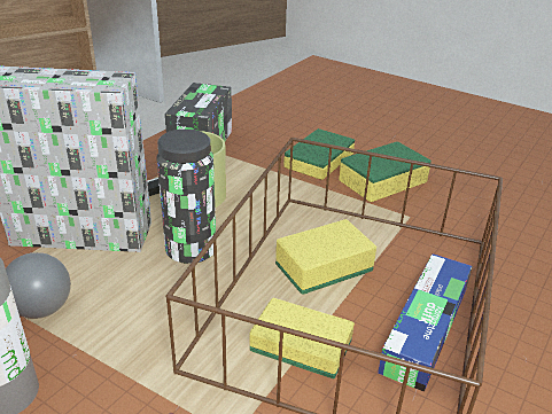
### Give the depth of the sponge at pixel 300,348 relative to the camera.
0.549 meters.

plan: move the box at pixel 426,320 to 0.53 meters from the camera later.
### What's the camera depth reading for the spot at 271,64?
4.038 meters.

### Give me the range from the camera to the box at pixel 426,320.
0.57 meters.

